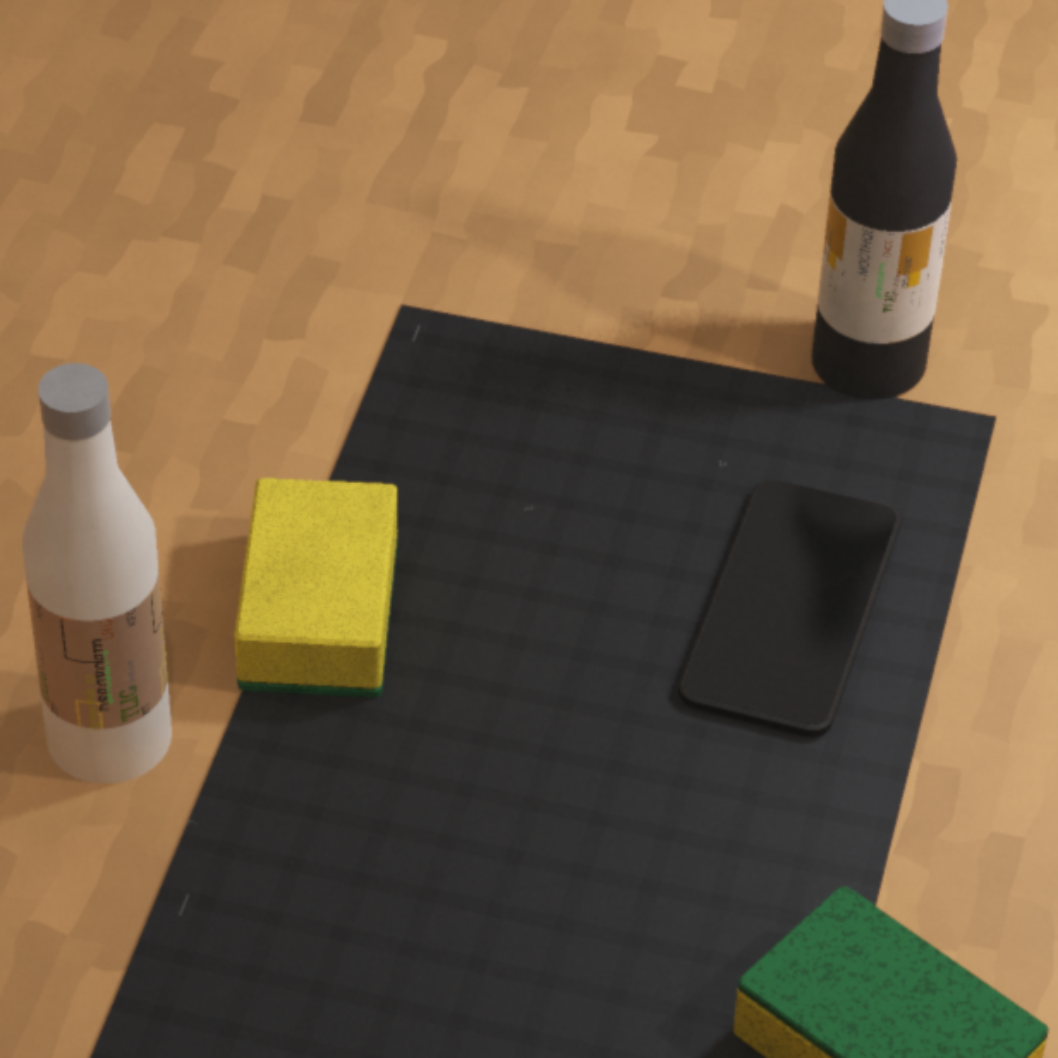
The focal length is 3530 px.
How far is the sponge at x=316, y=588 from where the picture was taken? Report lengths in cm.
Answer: 169 centimeters
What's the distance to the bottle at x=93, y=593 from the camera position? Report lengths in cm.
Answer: 157 centimeters
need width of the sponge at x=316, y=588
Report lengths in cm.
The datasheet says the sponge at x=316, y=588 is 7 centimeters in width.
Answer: 7 centimeters
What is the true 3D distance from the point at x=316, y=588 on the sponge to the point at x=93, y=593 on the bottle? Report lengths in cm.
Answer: 16 centimeters
